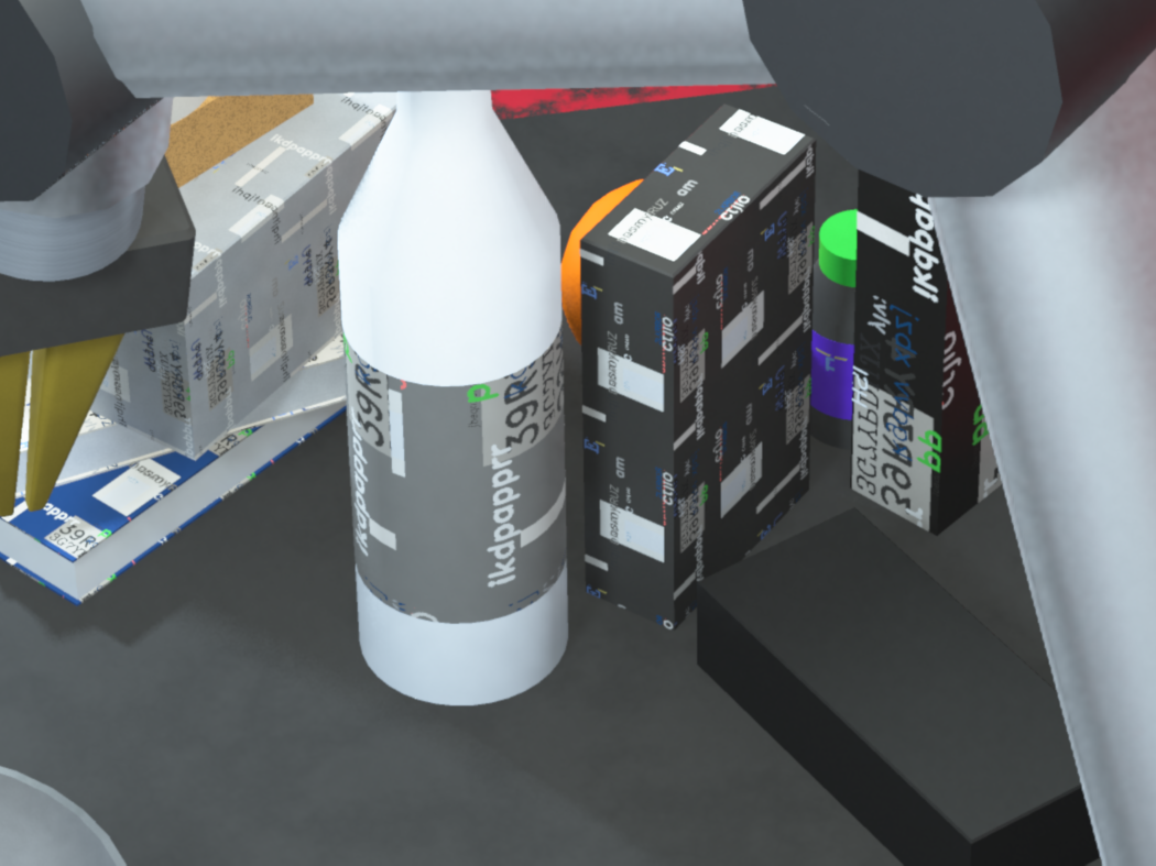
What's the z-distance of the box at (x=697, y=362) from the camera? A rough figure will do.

1.9 meters

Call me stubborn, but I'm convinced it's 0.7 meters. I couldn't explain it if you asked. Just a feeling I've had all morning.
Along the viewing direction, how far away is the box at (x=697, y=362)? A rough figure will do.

1.9 meters

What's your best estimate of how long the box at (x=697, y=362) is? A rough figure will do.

0.2 meters

